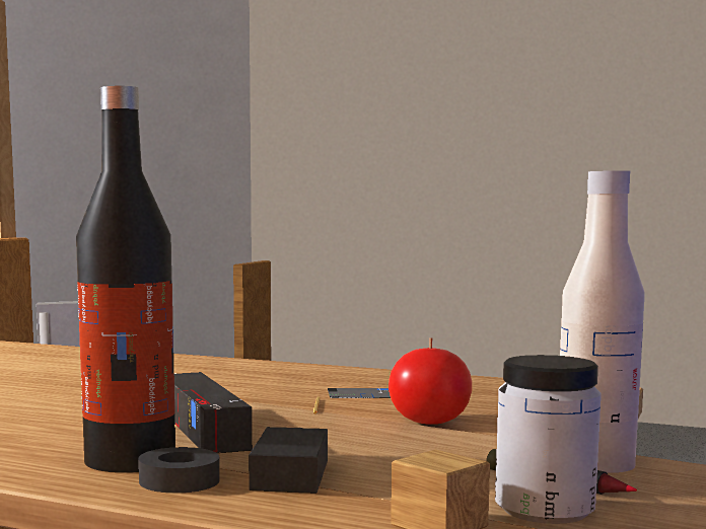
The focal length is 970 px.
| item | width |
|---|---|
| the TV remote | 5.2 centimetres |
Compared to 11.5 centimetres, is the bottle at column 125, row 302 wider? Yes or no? No.
